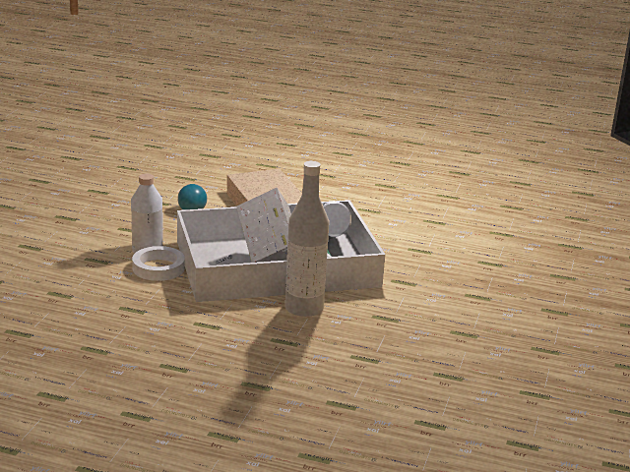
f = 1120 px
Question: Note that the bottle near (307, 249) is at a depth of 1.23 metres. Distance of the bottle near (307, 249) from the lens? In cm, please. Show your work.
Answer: Depth: about 123.0 cm (from the question)
So the depth is 123.0 cm.
